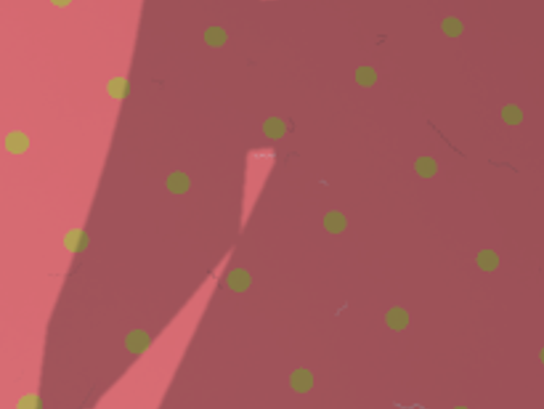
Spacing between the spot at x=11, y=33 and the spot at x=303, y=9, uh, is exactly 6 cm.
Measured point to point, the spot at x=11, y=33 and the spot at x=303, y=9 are 6 cm apart.
